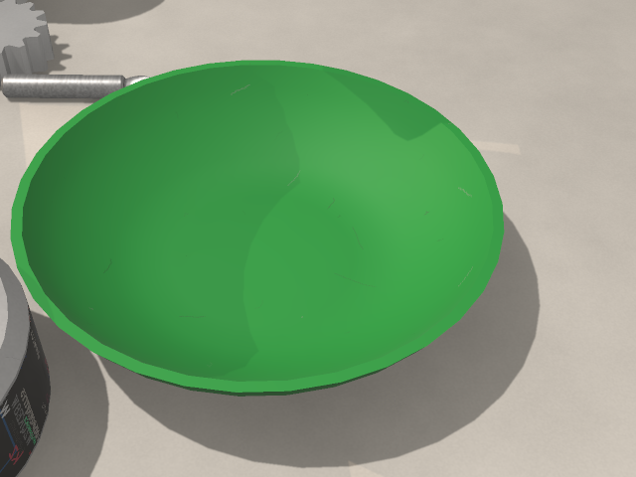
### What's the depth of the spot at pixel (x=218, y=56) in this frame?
342 millimetres

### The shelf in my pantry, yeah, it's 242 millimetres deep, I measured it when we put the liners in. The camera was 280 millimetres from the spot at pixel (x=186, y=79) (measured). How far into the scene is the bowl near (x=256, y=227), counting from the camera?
265 millimetres

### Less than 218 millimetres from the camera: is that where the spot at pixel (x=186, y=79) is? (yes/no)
No

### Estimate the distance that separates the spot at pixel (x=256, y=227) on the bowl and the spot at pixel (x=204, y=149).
37 millimetres

